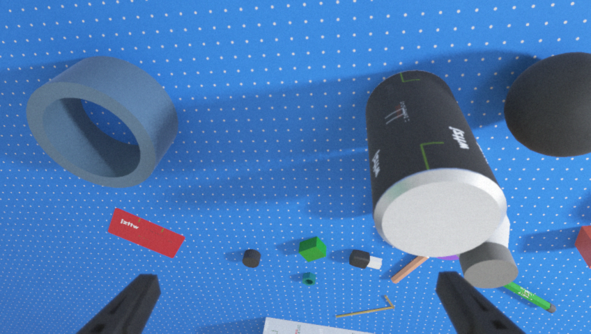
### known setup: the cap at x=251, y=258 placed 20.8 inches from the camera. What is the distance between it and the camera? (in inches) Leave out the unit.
20.8

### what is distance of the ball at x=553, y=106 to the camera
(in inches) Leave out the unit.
10.3

